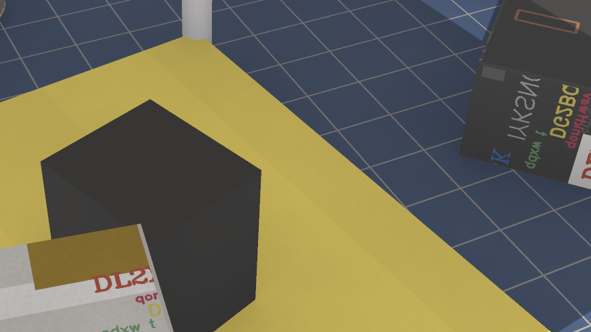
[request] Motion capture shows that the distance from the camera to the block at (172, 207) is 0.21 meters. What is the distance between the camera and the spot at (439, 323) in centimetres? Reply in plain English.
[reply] The camera is 24.5 centimeters from the spot at (439, 323).
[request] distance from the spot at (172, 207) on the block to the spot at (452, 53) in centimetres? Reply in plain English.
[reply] Straight line: 16.9 centimeters.
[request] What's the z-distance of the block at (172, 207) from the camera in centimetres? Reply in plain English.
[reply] The camera is 21 centimeters from the block at (172, 207).
